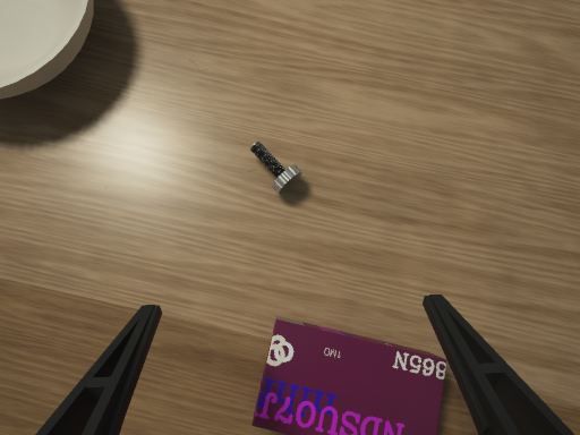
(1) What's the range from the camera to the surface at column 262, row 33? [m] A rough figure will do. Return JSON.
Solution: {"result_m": 0.23}
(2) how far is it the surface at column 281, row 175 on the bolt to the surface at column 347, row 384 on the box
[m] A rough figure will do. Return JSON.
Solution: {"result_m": 0.11}
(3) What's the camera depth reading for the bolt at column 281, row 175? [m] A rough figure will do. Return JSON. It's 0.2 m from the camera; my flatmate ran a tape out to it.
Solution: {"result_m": 0.2}
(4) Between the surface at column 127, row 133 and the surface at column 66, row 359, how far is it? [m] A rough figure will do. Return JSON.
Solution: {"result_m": 0.14}
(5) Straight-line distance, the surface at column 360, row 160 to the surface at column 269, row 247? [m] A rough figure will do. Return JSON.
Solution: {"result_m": 0.08}
